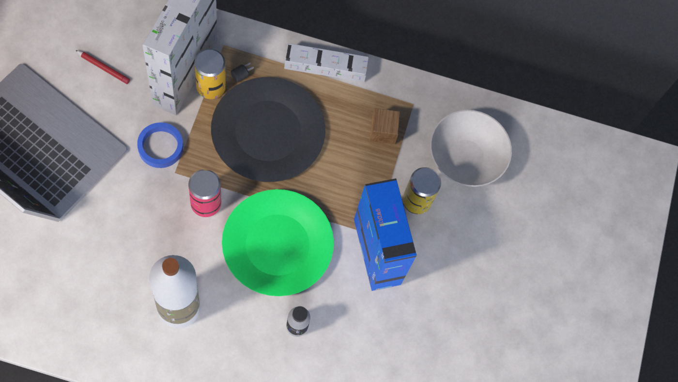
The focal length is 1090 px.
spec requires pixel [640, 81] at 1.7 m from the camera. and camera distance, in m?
2.81 m
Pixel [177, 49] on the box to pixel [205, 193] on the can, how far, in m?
0.3 m
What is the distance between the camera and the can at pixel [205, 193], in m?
2.23 m
